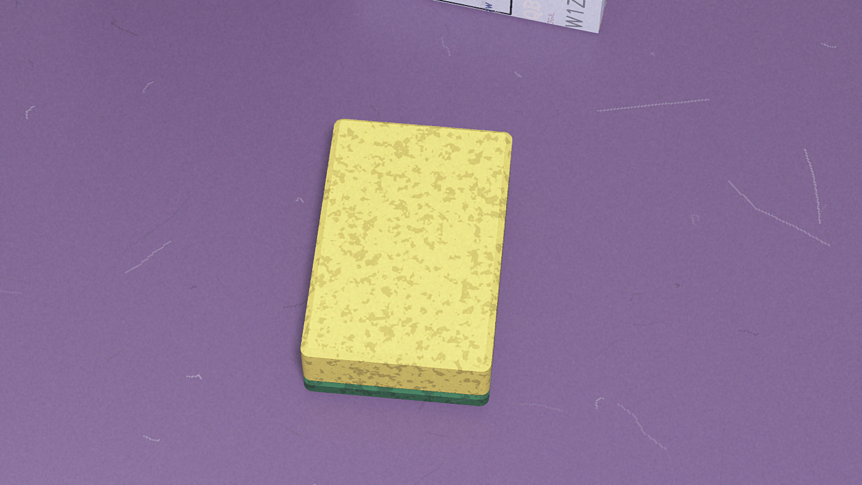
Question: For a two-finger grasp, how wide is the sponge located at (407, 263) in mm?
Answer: 57

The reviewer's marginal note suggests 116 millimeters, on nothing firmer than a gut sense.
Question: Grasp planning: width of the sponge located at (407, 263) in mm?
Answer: 57

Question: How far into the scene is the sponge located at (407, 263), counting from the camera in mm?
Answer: 639

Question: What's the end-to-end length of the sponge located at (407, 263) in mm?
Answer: 90

